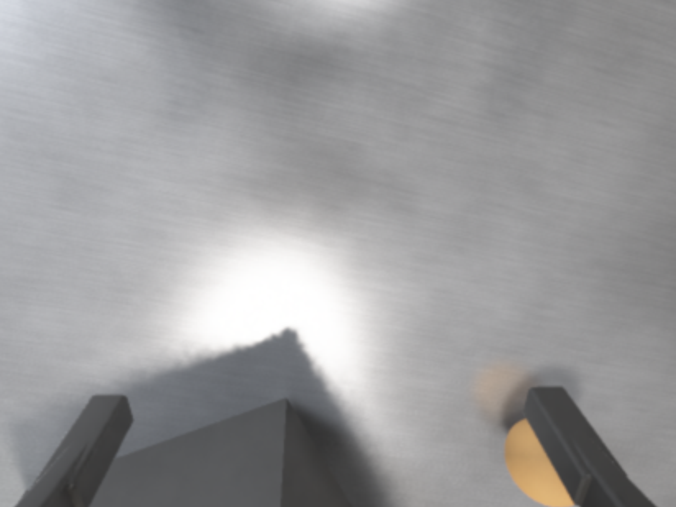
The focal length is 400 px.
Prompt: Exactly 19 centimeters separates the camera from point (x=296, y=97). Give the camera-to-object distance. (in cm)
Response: The z-distance from the camera to point (x=296, y=97) is 19 centimeters.

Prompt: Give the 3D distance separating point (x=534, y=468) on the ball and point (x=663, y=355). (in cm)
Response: Measured in 3D, the distance from point (x=534, y=468) on the ball to point (x=663, y=355) is 12 centimeters.

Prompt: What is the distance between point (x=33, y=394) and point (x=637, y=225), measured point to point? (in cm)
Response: Straight-line distance, point (x=33, y=394) to point (x=637, y=225): 38 centimeters.

